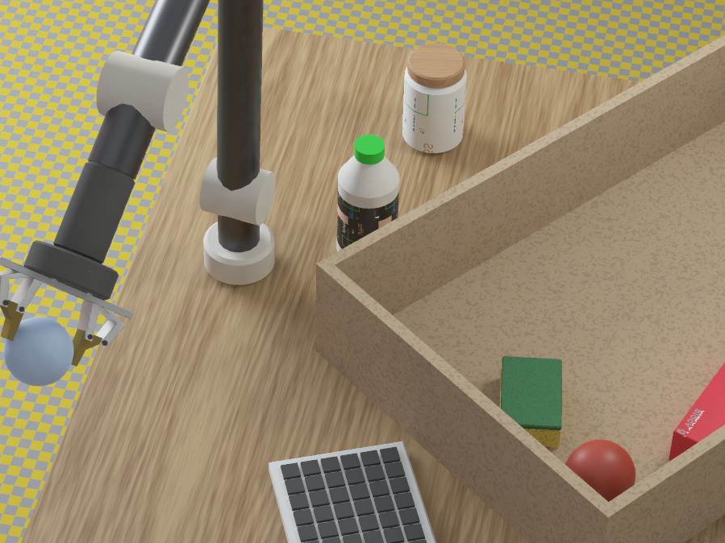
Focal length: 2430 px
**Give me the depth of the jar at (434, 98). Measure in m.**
2.54 meters

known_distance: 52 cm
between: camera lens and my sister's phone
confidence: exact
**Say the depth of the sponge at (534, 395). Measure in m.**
2.31 meters

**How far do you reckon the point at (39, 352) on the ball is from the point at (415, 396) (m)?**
0.44 meters

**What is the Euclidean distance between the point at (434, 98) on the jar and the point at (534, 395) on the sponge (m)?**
0.39 meters

